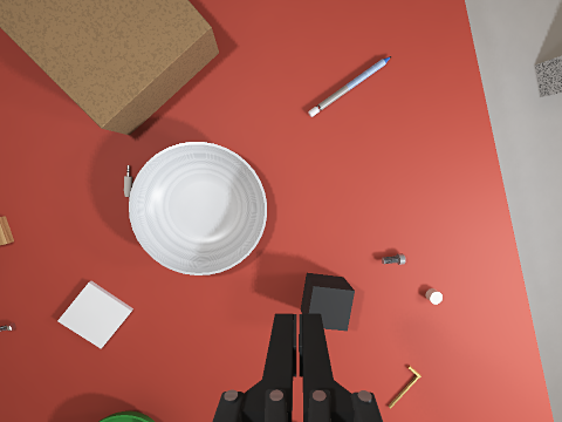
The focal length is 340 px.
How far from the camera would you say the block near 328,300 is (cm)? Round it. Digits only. 42
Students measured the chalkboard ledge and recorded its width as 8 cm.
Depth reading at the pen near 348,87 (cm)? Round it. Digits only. 43
